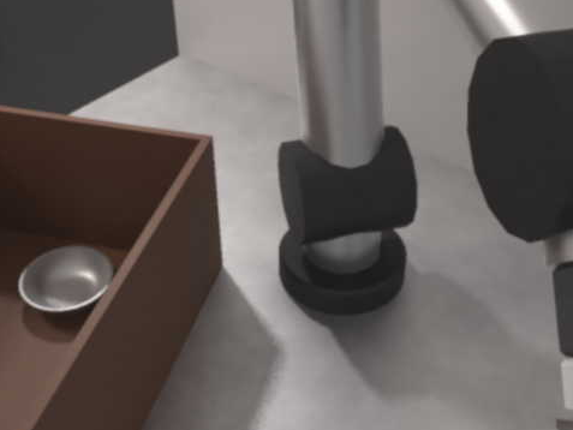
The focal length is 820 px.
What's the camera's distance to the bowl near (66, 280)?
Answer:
about 0.877 metres
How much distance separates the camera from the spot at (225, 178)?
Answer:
about 1.029 metres
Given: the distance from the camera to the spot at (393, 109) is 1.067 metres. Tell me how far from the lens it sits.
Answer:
1.067 metres
